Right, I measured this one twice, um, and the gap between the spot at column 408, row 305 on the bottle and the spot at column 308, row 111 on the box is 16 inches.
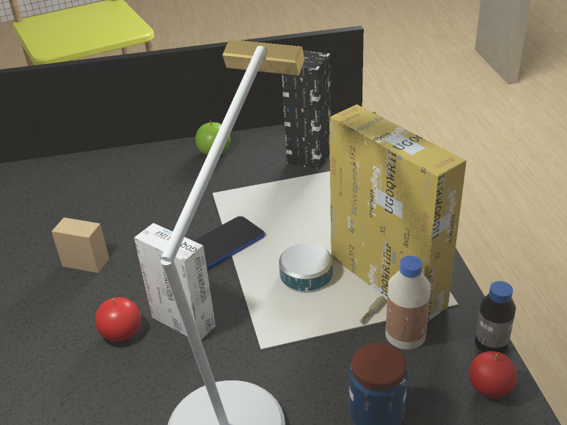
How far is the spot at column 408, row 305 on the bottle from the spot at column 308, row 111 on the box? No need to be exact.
16 inches
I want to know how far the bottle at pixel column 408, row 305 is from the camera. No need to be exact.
32 inches
